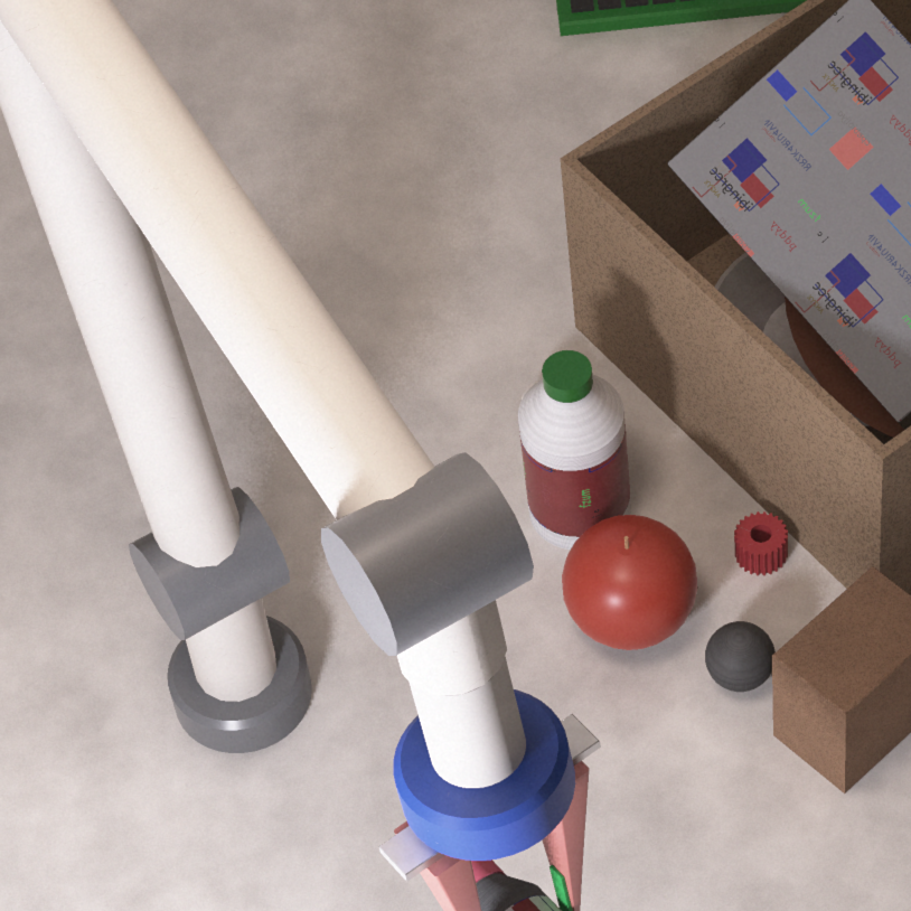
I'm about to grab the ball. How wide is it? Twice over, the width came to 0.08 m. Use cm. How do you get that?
Actual size ≈ 8.0 cm (as stated)
So the width is 8.0 cm.
